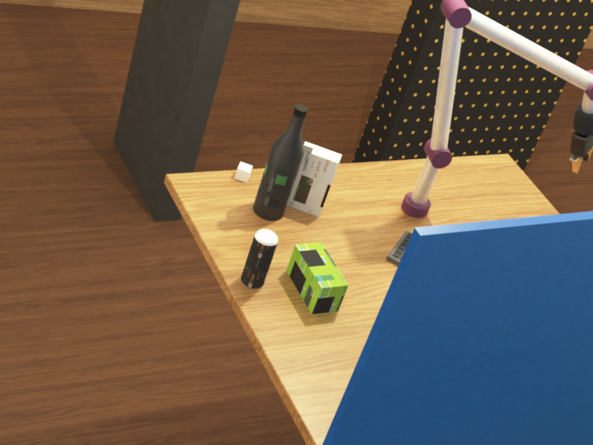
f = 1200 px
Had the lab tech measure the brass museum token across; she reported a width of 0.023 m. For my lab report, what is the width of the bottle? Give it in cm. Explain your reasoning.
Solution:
Distance ≈ 276.3 cm
Opposite edges: (268, 157), (299, 167)
Apparent size = √((299 − 268)² + (167 − 157)²) = 33 px
Physical size = distance × apparent size ÷ focal length = 276.3 × 33 ÷ 1200 = 7.6 cm
